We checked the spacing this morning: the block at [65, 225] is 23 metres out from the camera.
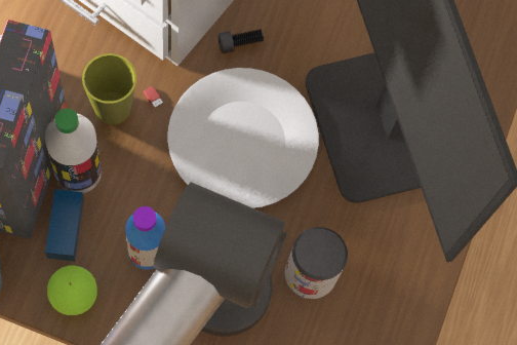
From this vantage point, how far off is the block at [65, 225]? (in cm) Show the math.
23 metres can't be right, so I'll go by the picture.
Actual span ≈ 9.7 cm
Endpoints: (59, 258), (69, 191)
Span in the image = √((69 − 59)² + (258 − 191)²) = 68 px
Focal length ≈ 1140 px
Depth = focal length × actual span / span in the image = 1140 × 9.7 / 68 = 162.6 cm
